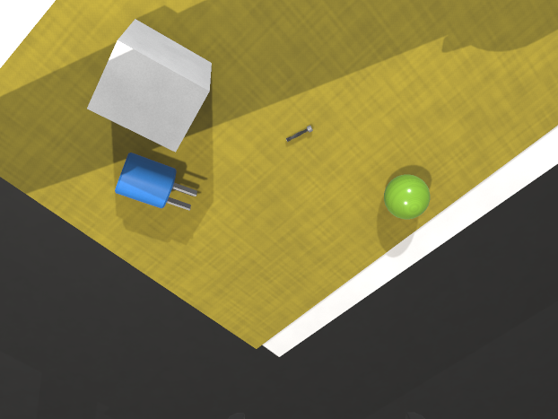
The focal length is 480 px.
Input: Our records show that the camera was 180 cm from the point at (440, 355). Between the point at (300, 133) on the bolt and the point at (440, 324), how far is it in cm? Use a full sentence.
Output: The point at (300, 133) on the bolt and the point at (440, 324) are 154.8 cm apart.
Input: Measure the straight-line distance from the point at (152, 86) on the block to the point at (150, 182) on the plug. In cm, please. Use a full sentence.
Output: The direct distance between the point at (152, 86) on the block and the point at (150, 182) on the plug works out to 8.2 cm.
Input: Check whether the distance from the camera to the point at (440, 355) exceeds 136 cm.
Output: yes
